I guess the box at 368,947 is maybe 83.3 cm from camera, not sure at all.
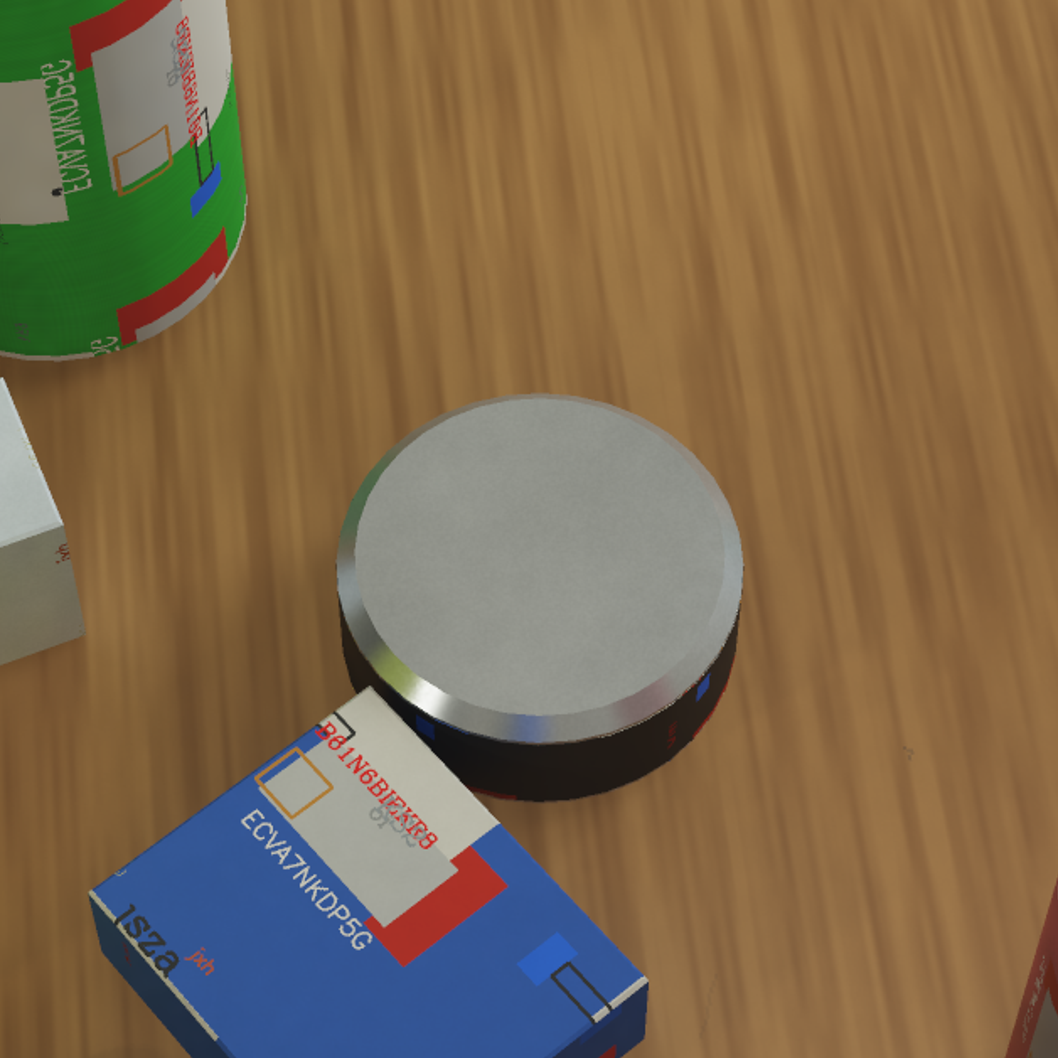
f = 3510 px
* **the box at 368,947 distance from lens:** 68.8 cm.
